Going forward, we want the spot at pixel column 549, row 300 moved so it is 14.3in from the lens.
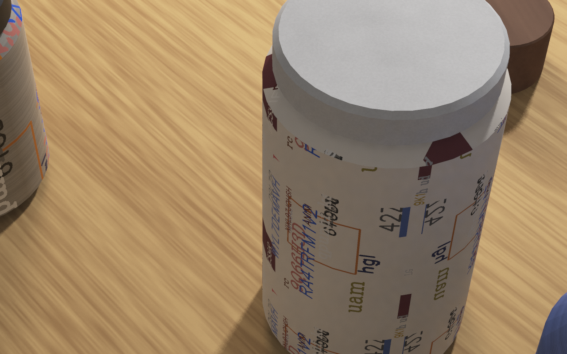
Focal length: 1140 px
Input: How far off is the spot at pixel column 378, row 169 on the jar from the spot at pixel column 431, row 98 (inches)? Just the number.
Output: 1.1
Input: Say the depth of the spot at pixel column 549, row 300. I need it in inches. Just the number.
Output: 19
